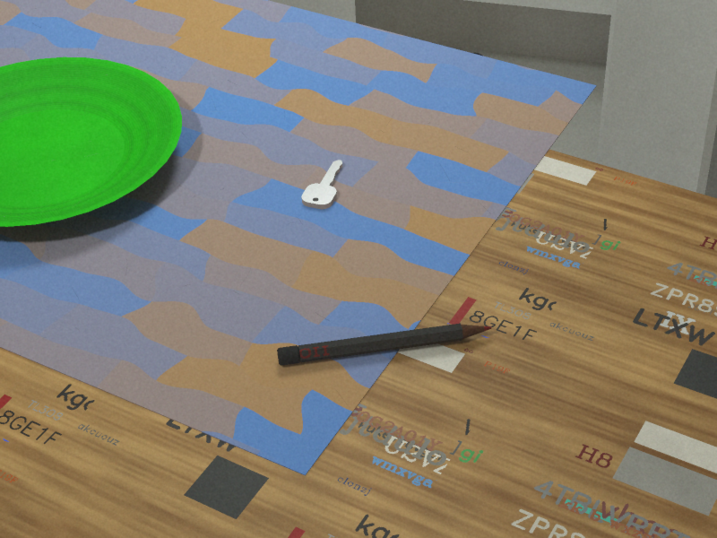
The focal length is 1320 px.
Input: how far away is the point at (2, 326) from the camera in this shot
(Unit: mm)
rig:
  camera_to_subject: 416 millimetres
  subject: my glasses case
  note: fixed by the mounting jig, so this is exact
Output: 765 millimetres
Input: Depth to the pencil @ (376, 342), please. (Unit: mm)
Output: 732 millimetres
